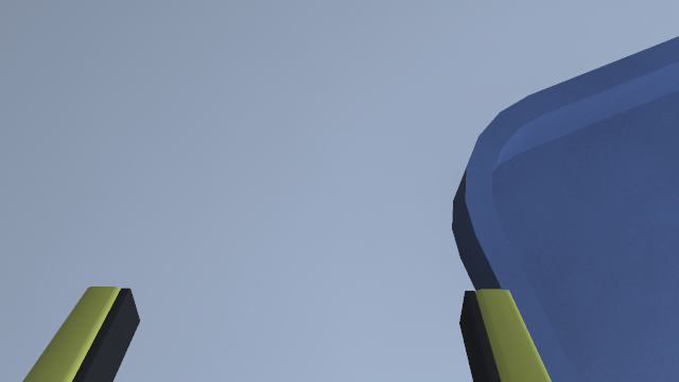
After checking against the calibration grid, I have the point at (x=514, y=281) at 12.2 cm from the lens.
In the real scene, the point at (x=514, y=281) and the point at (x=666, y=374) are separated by 5.4 cm, point to point.
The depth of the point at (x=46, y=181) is 17.4 cm.
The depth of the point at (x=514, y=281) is 12.2 cm.
